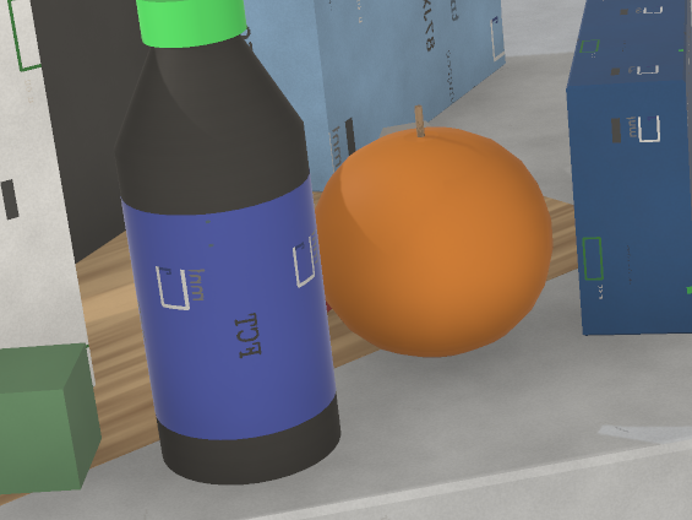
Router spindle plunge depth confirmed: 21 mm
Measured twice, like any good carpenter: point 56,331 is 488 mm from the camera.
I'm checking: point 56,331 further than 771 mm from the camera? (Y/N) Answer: N
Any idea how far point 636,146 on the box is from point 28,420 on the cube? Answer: 171 mm
